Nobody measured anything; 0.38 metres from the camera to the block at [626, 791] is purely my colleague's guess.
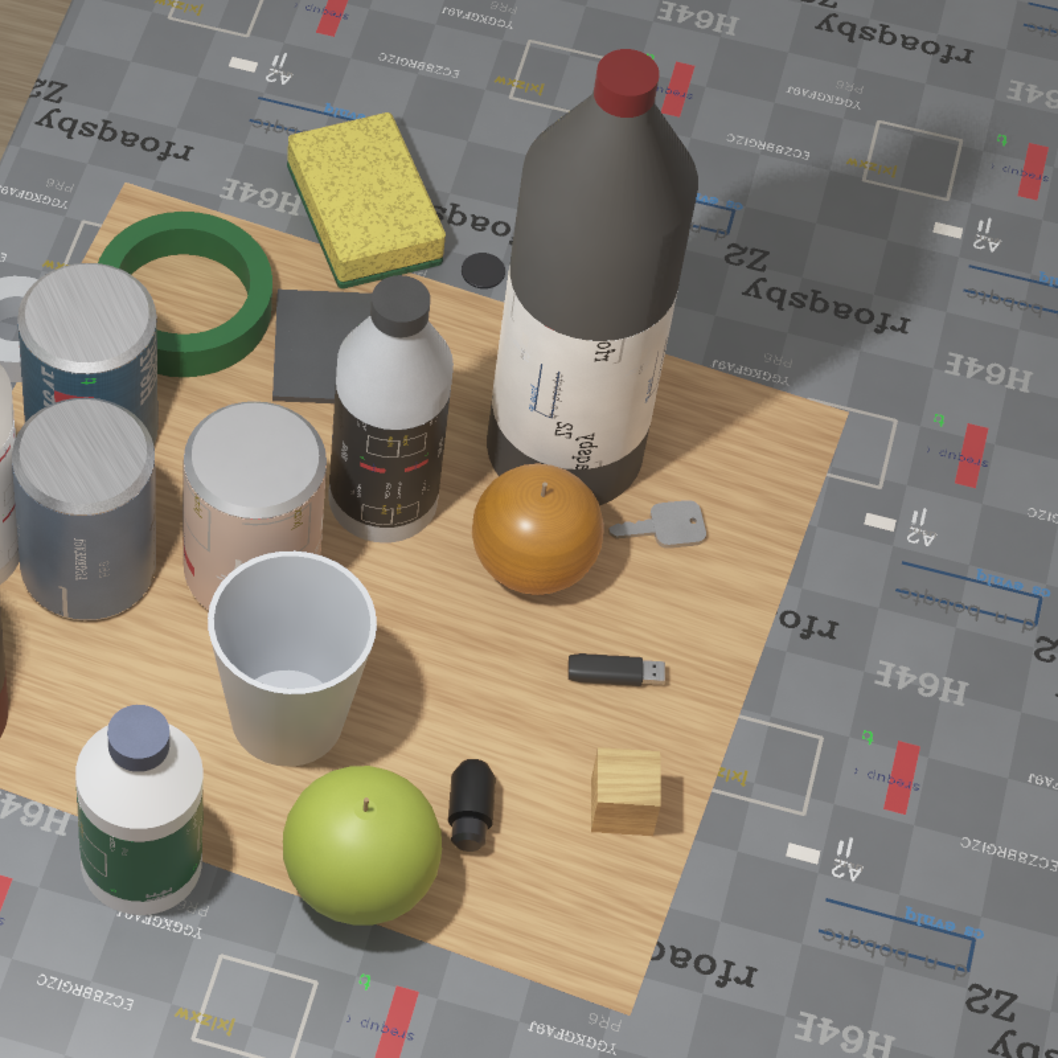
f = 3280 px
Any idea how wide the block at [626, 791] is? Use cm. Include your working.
Depth: about 167.4 cm
Opposite edges: (592, 789), (659, 793)
Size in pixels = sqrt((659 - 592)^2 + (793 - 789)^2) = 67 px
Physical size = depth * size in pixels / focal length = 167.4 * 67 / 3280 = 3.4 cm
